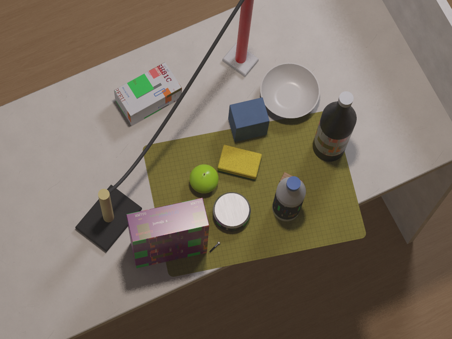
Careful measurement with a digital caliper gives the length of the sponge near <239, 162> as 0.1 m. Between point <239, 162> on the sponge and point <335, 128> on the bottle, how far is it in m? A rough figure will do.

Around 0.3 m

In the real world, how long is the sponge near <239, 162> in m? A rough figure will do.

0.1 m

